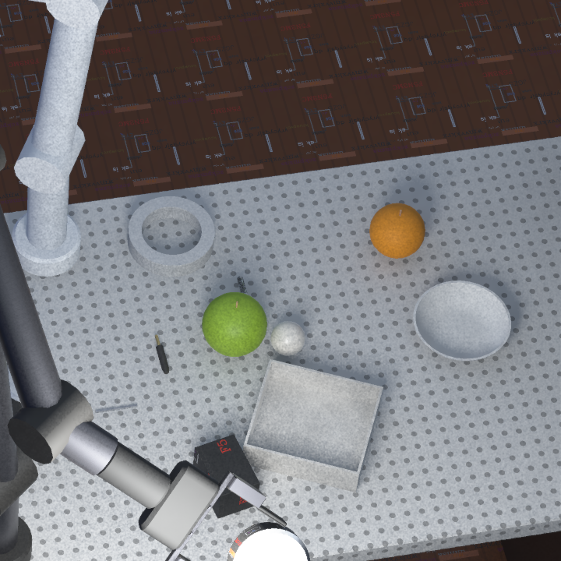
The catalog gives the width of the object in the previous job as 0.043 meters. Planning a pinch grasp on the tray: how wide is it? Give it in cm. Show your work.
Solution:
Distance ≈ 420.5 cm
Edges: (254, 410), (370, 440)
Span in the image = √((370 - 254)² + (440 - 410)²) = 120 px
Focal length ≈ 3450 px
Actual span = distance × span in the image / focal length = 420.5 × 120 / 3450 = 14.6 cm
